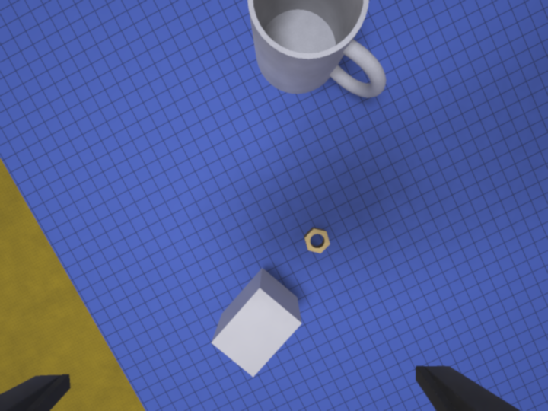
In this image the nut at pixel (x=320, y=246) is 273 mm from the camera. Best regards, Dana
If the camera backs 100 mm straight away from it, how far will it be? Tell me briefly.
Going by the figure you gave, it's 373 mm.
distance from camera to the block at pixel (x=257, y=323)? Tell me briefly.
The camera is 236 mm from the block at pixel (x=257, y=323).
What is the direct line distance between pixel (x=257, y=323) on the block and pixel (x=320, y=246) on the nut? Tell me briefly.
Straight line: 74 mm.
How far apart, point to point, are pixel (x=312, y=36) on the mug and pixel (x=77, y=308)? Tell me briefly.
857 mm
